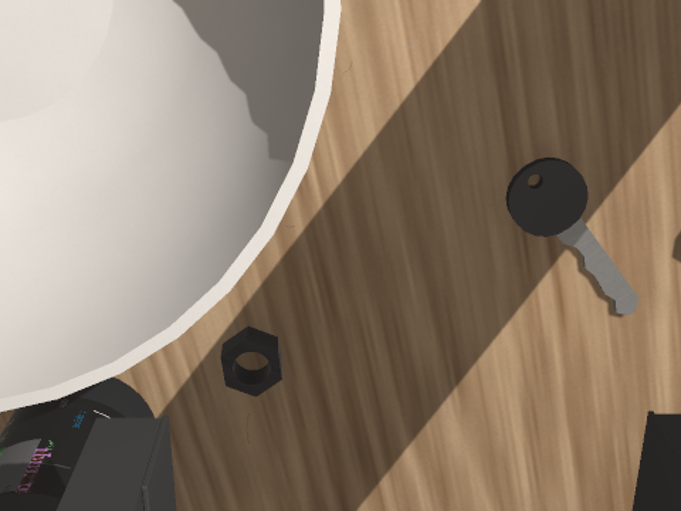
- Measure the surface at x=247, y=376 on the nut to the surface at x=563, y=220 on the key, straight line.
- 9.8 cm
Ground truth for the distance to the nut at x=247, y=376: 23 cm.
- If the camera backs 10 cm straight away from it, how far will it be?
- 33 cm
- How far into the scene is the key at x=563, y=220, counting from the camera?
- 22 cm
